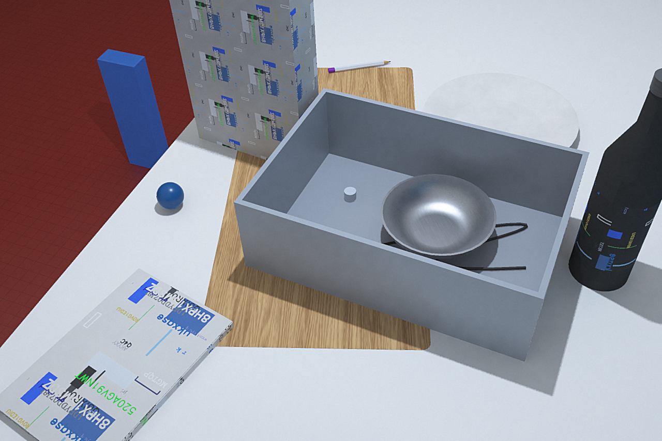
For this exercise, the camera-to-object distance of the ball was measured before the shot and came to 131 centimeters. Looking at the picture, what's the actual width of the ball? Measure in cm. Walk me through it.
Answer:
Depth ≈ 131.0 cm (given)
Endpoints: (156, 195), (183, 195)
Apparent span = 183 - 156 = 27 px
Focal length ≈ 700 px
True span = depth × apparent span / focal length = 131.0 × 27 / 700 = 5.1 cm
